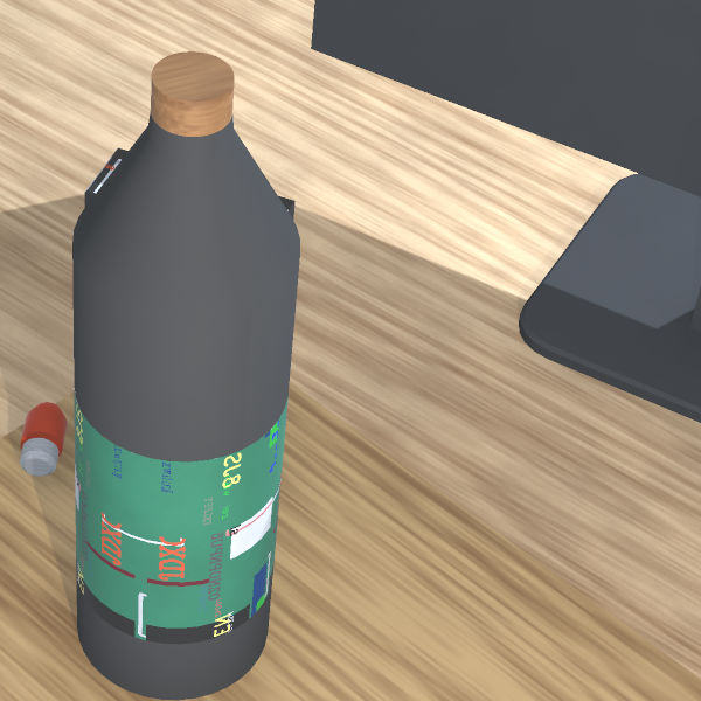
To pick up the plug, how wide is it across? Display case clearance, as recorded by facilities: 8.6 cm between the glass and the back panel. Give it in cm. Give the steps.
Distance from the camera ≈ 104.8 cm
Edges: (23, 435), (63, 443)
Size in the image = √((63 − 23)² + (443 − 435)²) = 41 px
Focal length ≈ 2150 px
Real size = distance from the camera × size in the image / focal length = 104.8 × 41 / 2150 = 2.0 cm
